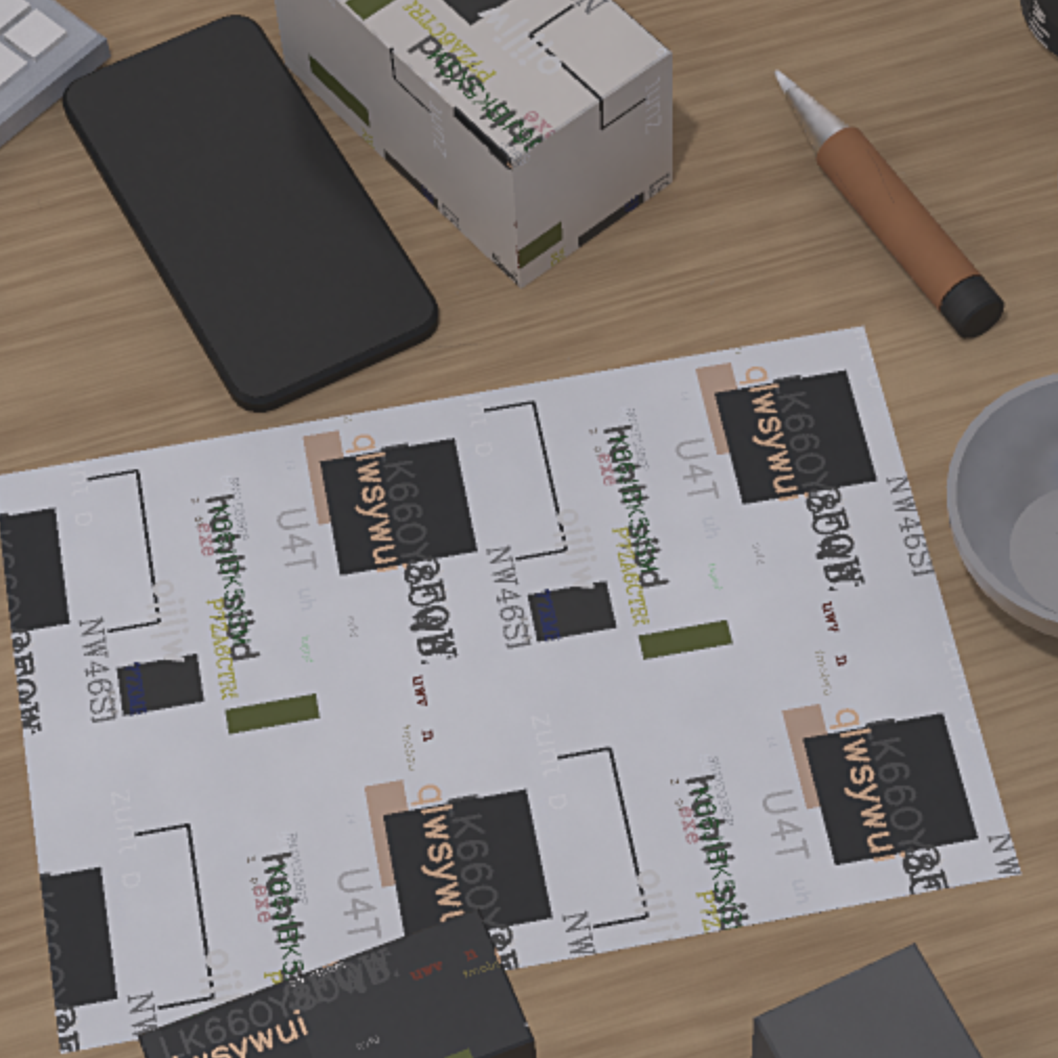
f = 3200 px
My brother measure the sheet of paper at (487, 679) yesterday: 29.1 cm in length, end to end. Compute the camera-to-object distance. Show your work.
Physical size = 29.1 cm, as given
Edge pixels: (28, 765), (938, 594)
Apparent size = sqrt((938 - 28)**2 + (765 - 594)**2) = 926 px
Depth = focal length * physical size / apparent size = 3200 * 29.1 / 926 = 100.6 cm
